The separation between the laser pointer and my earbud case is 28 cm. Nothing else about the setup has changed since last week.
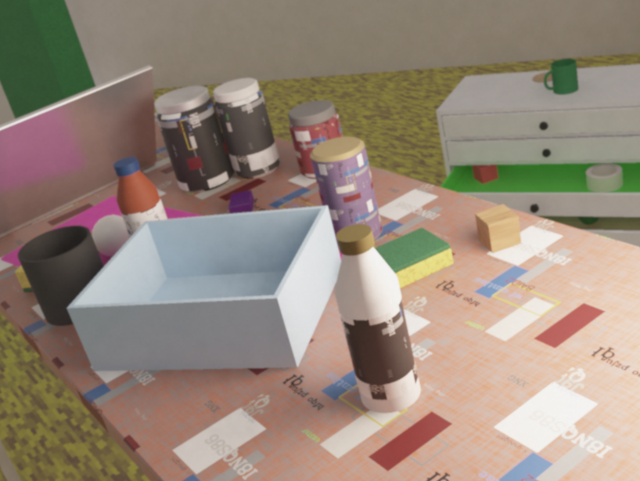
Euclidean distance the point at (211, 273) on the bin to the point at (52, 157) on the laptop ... 40 cm
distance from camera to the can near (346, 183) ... 99 cm
